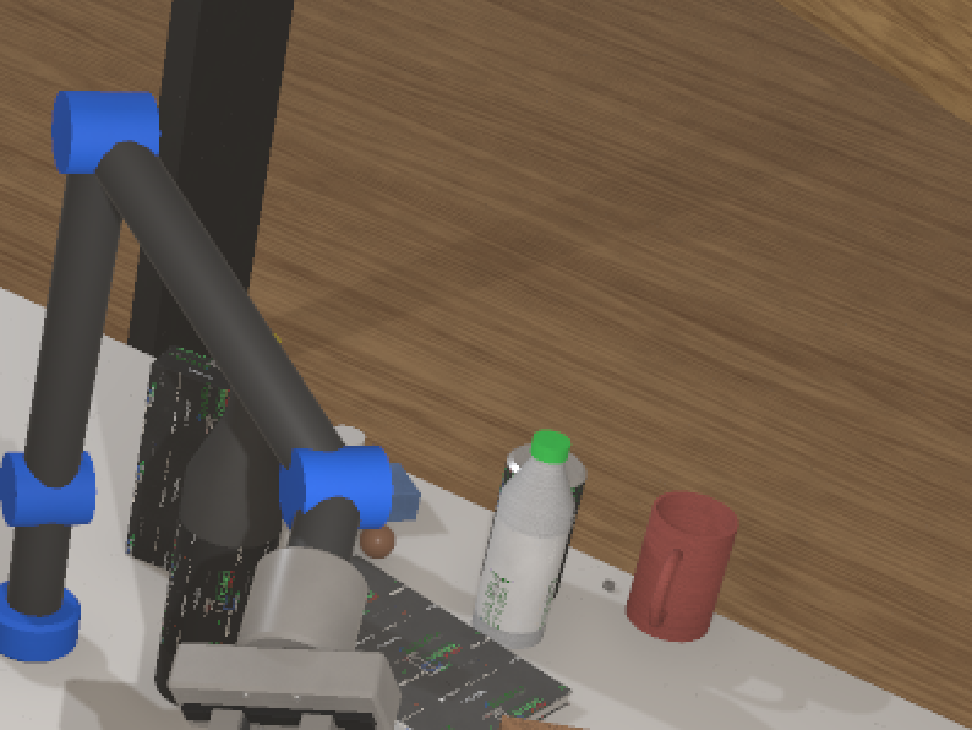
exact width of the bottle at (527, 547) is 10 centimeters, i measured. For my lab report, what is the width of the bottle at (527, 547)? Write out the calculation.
Real size ≈ 10.0 cm (given)
There's nothing to calculate: the width is 10.0 cm.
